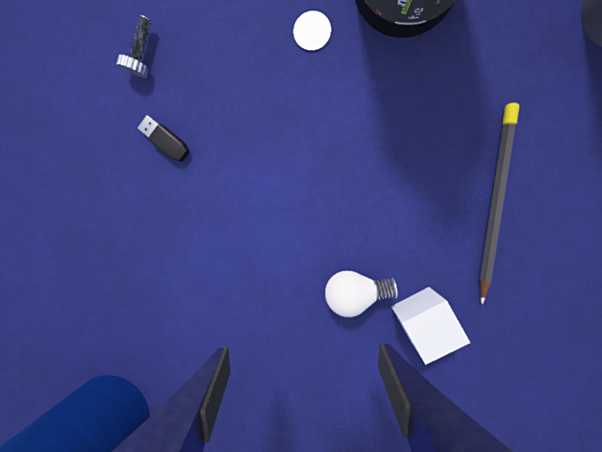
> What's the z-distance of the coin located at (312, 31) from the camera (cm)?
About 20.4cm
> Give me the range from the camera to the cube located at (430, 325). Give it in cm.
About 18.4cm
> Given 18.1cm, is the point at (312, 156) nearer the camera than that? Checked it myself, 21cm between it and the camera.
No
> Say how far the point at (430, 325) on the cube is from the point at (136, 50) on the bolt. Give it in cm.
About 26.7cm
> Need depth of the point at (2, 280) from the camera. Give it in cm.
About 23.6cm
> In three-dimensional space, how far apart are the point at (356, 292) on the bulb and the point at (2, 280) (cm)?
About 28.1cm
